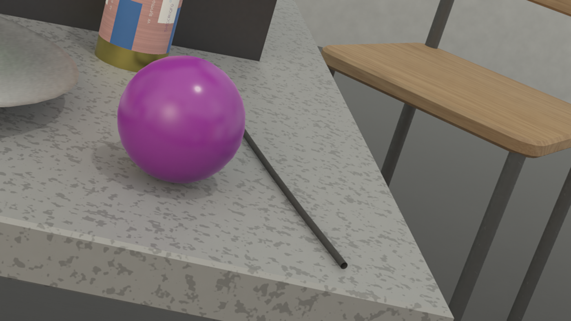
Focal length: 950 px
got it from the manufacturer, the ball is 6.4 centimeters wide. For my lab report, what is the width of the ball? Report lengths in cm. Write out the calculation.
True size ≈ 6.4 cm (given)
No estimate is needed, so the answer is 6.4 cm.
